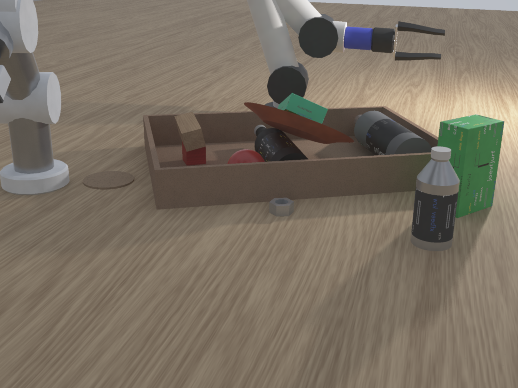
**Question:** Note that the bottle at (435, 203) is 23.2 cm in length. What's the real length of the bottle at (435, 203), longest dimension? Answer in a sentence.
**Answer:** The span of the bottle at (435, 203) along its longest direction is 23.2 cm.

